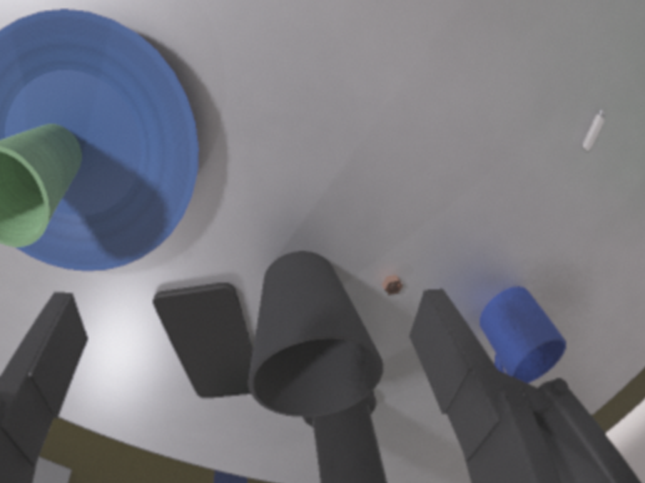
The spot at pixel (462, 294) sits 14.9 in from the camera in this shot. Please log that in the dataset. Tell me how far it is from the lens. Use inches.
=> It's 14.9 in away.
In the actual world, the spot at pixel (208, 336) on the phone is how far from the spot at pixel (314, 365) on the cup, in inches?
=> It comes to 4.3 in.
